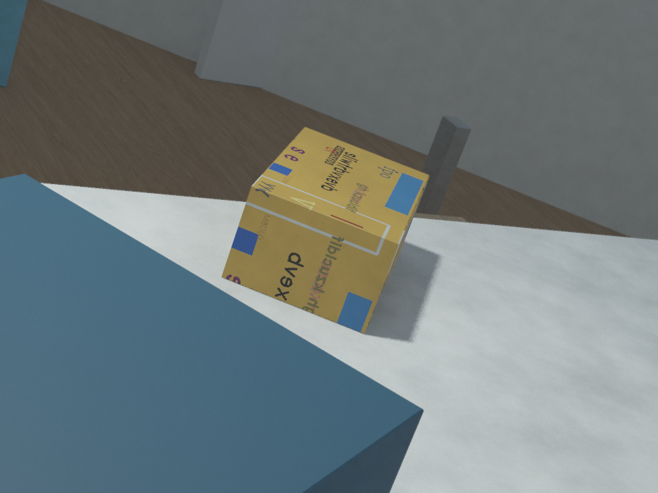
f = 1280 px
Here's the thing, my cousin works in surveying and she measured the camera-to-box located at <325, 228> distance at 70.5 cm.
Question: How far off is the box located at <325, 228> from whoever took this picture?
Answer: The distance from the camera to the box located at <325, 228> is 70.5 cm.

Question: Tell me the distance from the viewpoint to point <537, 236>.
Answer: Point <537, 236> is at a depth of 97.5 cm.

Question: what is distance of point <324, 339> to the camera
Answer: The range from the camera to point <324, 339> is 70 cm.

